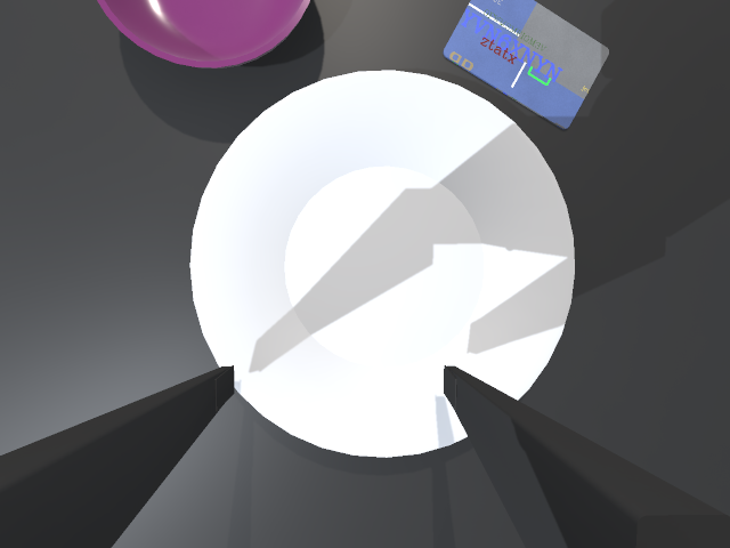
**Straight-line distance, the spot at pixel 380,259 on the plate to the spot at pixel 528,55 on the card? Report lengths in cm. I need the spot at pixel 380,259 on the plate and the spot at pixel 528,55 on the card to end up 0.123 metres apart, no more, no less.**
Around 14.7 cm

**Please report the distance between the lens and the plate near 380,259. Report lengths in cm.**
Around 14.6 cm

